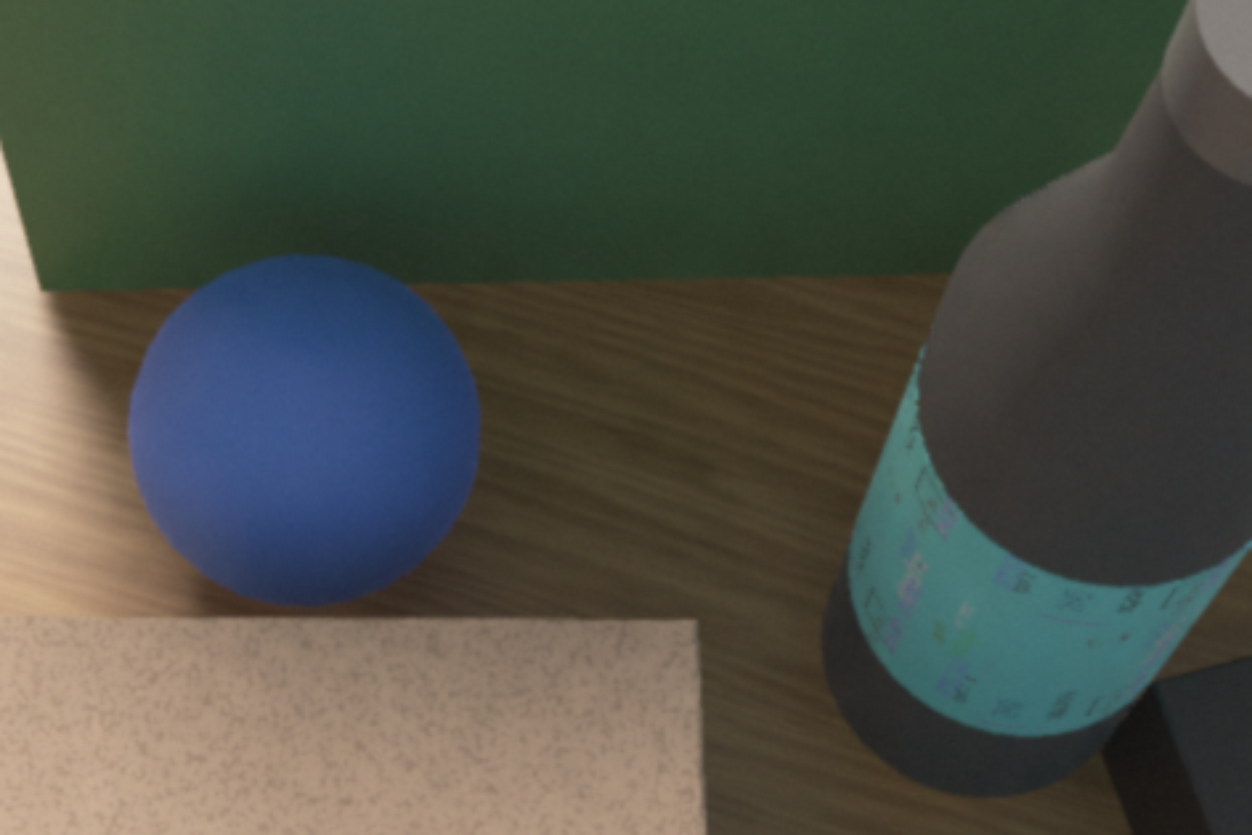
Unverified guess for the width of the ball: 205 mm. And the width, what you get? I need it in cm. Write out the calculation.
Distance from the camera ~ 51.4 cm
Endpoints: (182, 552), (427, 306)
Span in the image = sqrt((427 - 182)**2 + (552 - 306)**2) = 347 px
Focal length ~ 2780 px
Actual span = distance from the camera * span in the image / focal length = 51.4 * 347 / 2780 = 6.4 cm
